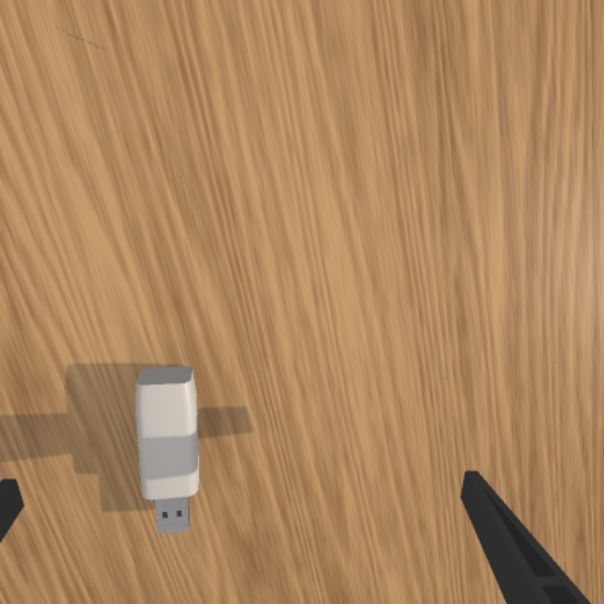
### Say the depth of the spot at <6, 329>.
11.1 cm

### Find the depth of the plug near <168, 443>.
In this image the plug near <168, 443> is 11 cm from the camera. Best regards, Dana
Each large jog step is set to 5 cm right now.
11 cm

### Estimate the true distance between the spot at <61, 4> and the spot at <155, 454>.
9.9 cm

